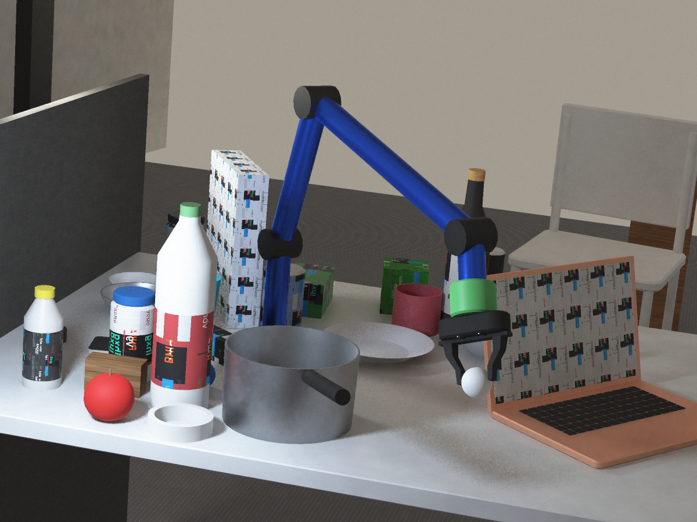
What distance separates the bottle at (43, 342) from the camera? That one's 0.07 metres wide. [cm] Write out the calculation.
Actual size = 7.0 cm (as stated)
Opposite edges: (23, 337), (63, 338)
Apparent size = √((63 - 23)² + (338 - 337)²) = 40 px
Focal length ≈ 1540 px
Distance from the camera = focal length × actual size / apparent size = 1540 × 7.0 / 40 = 269.5 cm
